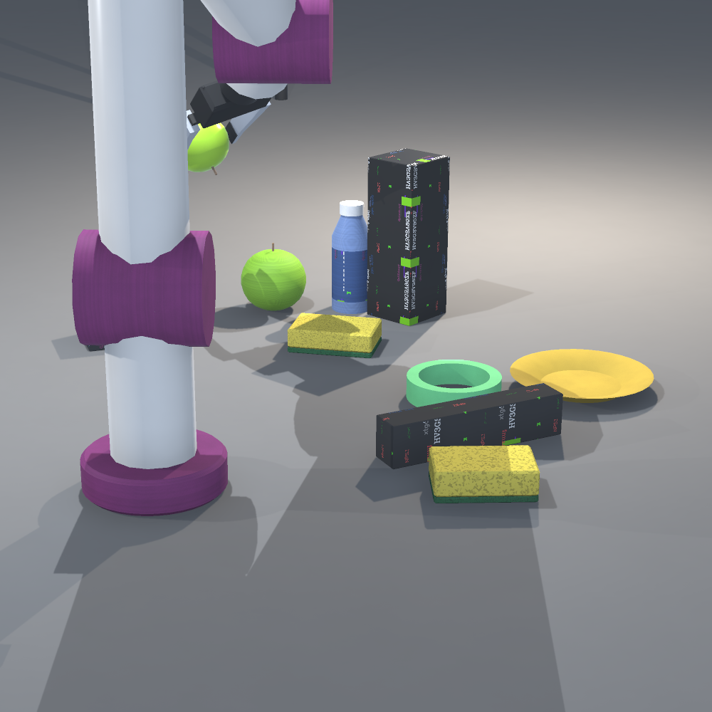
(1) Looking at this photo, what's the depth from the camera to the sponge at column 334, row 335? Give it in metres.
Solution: 1.735
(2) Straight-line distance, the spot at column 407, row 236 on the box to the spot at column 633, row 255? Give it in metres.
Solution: 0.466
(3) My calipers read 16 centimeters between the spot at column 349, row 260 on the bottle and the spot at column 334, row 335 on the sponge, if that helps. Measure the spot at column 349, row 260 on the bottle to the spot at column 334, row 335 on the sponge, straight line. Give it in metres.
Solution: 0.16
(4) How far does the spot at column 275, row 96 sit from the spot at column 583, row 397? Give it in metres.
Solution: 1.831
